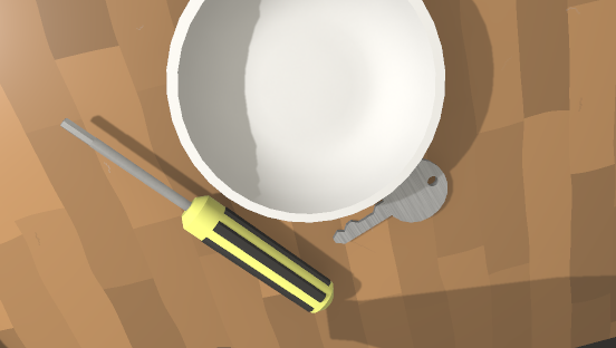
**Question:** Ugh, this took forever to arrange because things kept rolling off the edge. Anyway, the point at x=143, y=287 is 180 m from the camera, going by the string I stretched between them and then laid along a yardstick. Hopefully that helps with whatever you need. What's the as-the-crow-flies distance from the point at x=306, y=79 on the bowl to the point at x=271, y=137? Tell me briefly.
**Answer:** roughly 22 mm

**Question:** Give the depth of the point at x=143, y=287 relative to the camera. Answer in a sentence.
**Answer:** Roughly 180 mm. The 180 m figure must have the wrong number or unit.

